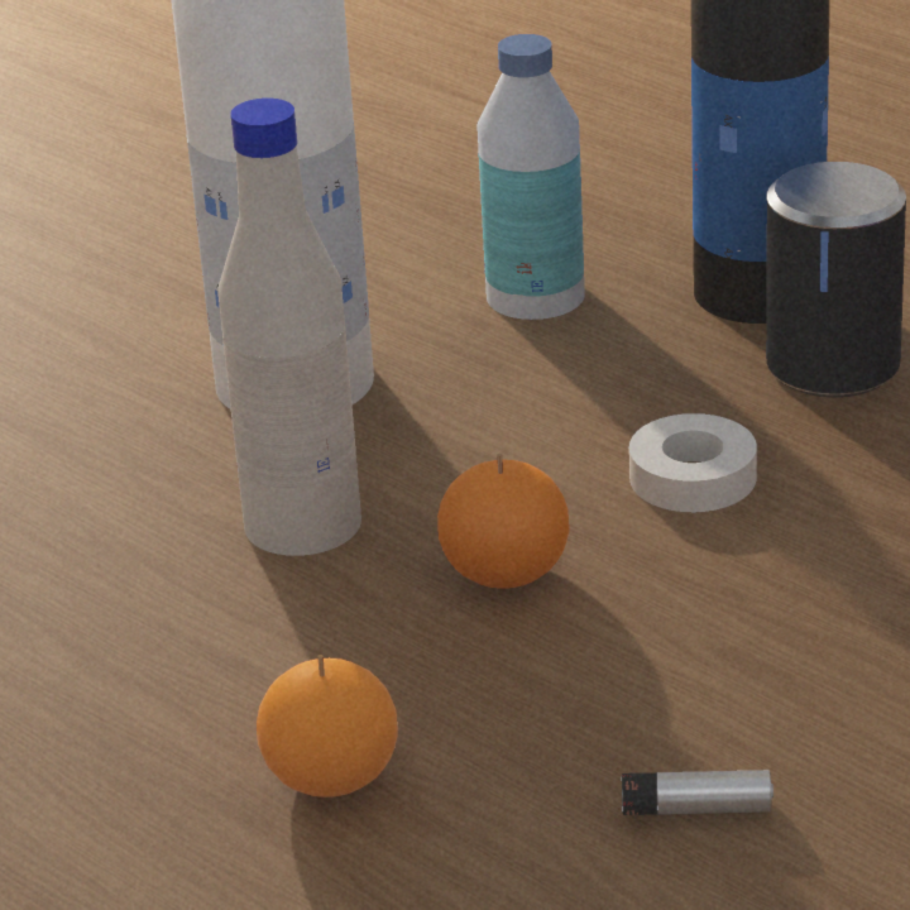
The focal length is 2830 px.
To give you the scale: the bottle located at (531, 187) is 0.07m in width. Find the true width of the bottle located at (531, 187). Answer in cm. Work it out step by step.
True size ≈ 7.0 cm (your figure)
There's nothing to calculate: the width is 7.0 cm.
